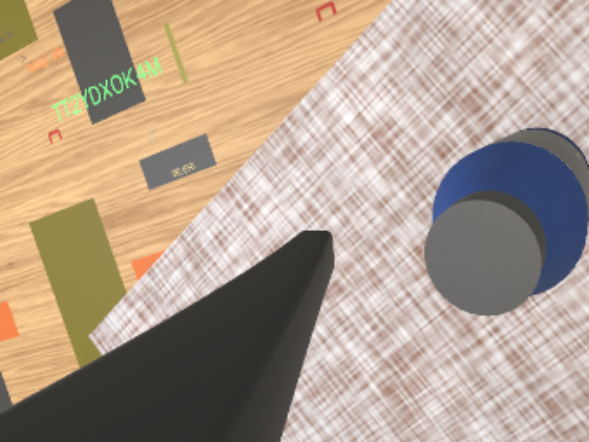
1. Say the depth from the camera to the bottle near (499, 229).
approx. 0.118 meters
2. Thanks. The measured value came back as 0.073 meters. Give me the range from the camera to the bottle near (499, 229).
0.073 meters
